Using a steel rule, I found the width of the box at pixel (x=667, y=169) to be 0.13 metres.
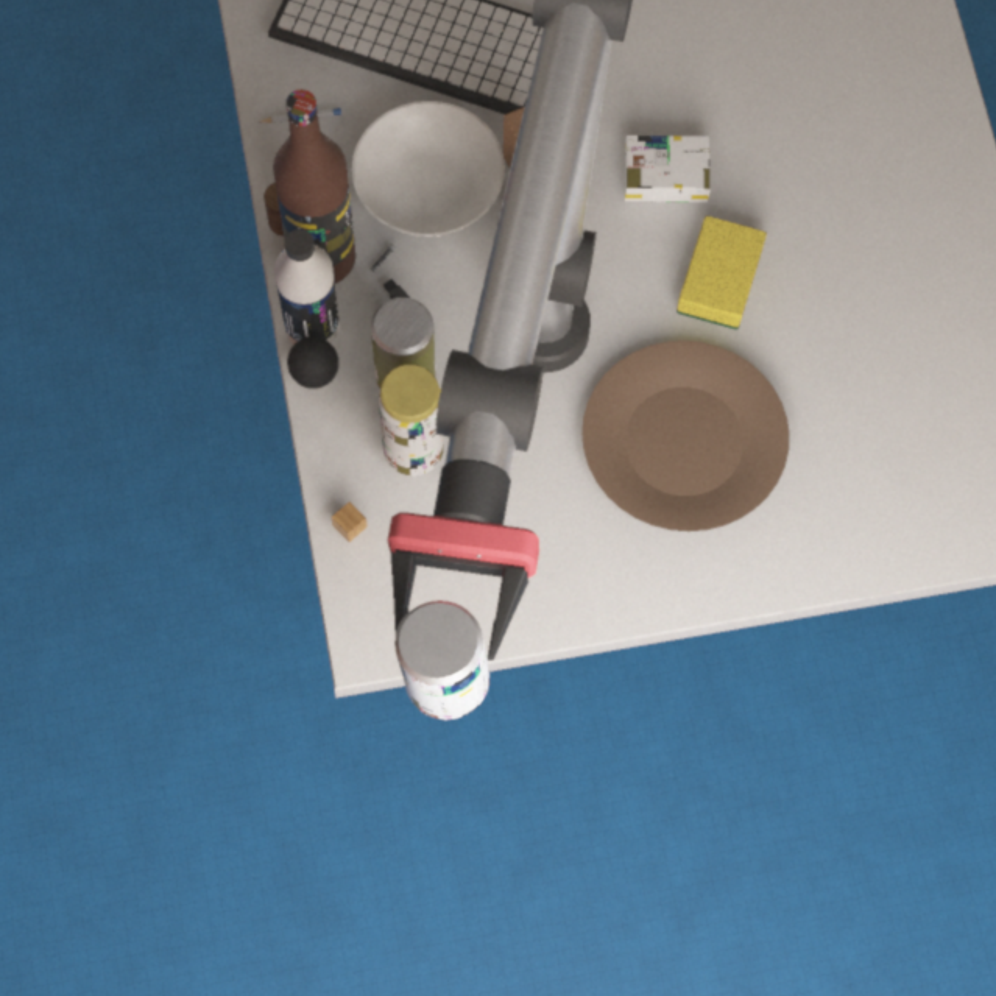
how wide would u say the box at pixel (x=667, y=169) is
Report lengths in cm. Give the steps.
Real span = 13.0 cm (your figure)
No estimate is needed, so the answer is 13.0 cm.
